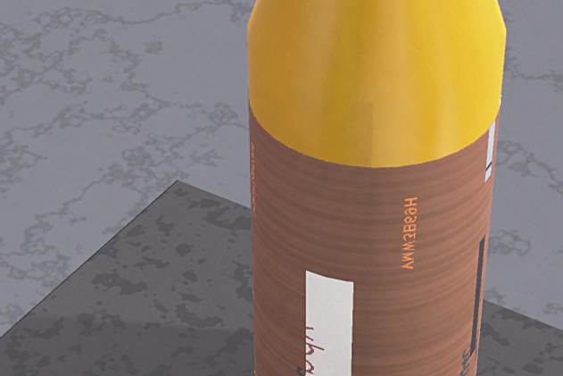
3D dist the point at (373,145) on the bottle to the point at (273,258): 3.6 cm
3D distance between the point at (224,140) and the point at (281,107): 163.2 cm
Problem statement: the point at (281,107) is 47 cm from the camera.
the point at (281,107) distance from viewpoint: 47 cm
